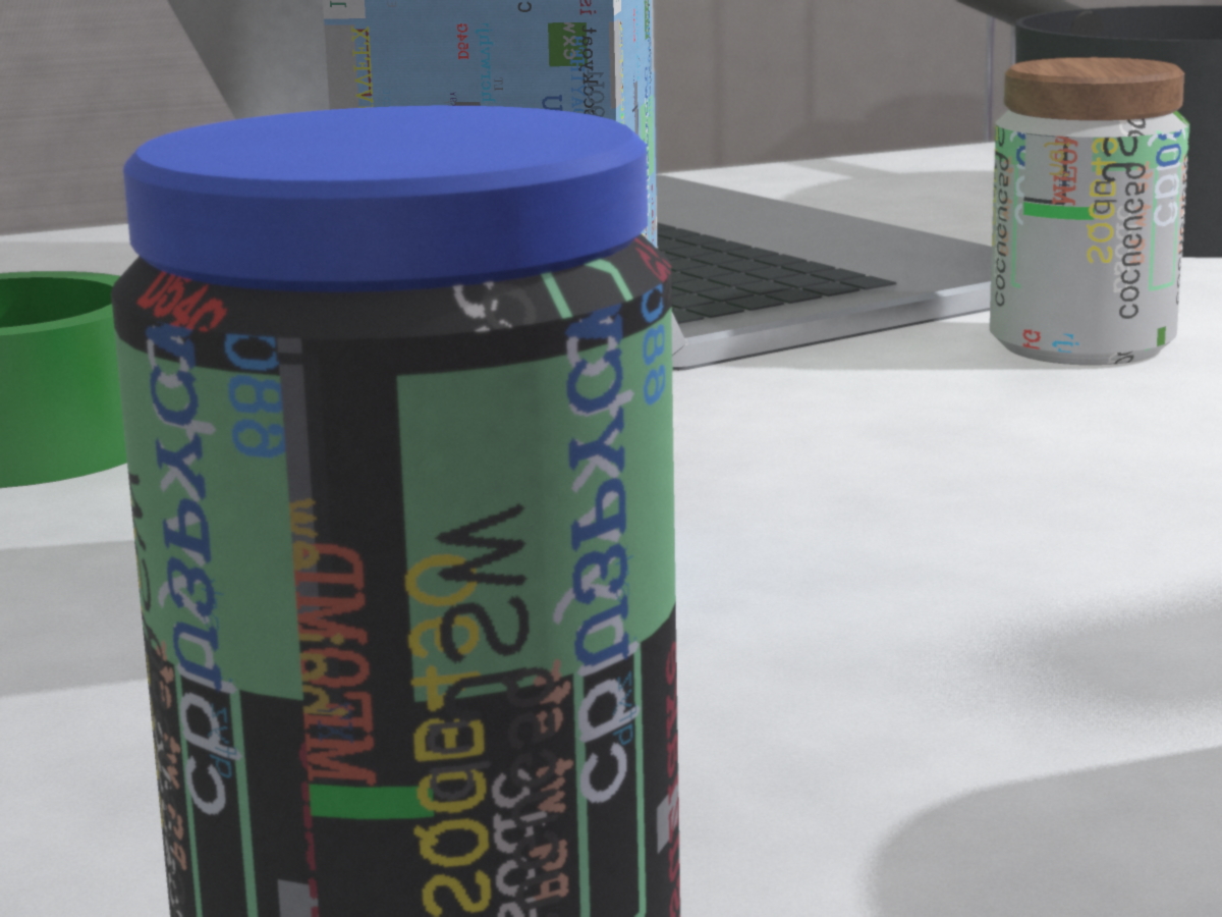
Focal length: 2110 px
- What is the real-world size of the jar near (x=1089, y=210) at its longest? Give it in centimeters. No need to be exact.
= 11
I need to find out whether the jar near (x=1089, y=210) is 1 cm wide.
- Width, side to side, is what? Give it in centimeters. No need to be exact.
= 7
